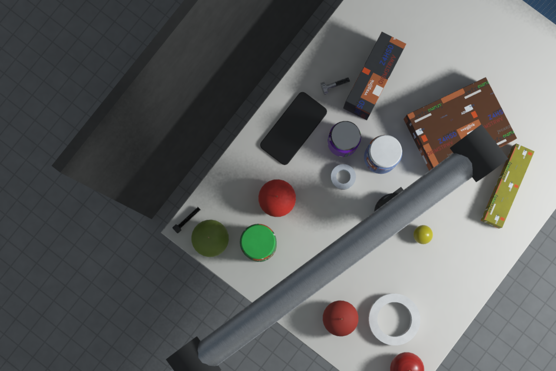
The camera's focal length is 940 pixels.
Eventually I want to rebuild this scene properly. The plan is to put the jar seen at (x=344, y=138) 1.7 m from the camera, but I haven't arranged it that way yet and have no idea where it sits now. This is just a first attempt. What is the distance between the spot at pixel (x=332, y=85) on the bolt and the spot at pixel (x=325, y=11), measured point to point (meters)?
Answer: 0.87
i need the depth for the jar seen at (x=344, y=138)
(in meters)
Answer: 2.04
